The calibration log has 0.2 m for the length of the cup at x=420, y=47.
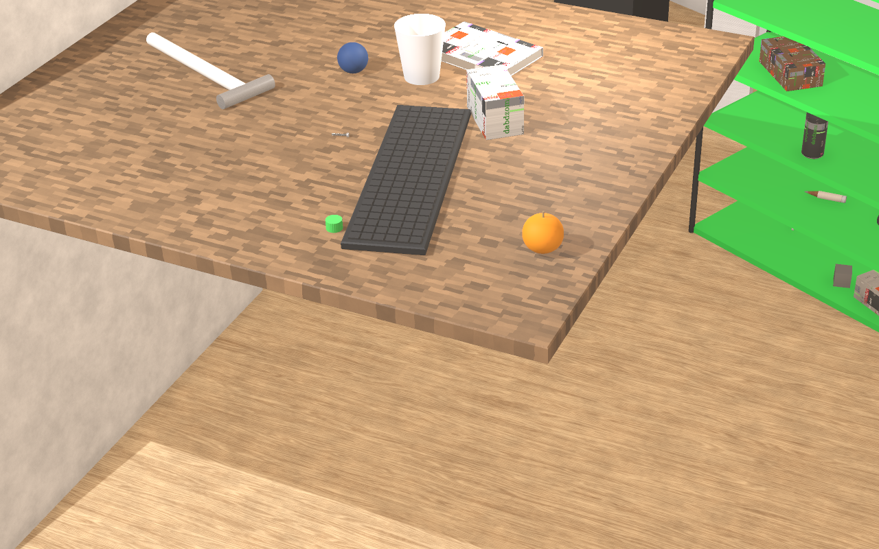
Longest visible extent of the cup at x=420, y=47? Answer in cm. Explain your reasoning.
Actual size ≈ 20.0 cm (your figure)
So the length is 20.0 cm.
